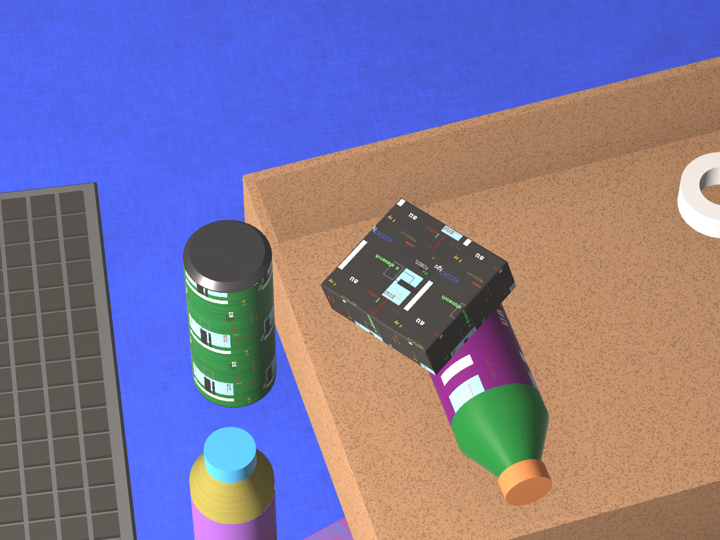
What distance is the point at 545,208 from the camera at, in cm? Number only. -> 177
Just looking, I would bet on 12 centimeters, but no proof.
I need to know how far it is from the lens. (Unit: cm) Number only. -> 177
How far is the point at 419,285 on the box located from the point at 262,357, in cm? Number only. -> 11
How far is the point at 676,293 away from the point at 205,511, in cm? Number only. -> 36
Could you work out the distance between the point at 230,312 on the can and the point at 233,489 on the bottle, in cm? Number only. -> 11
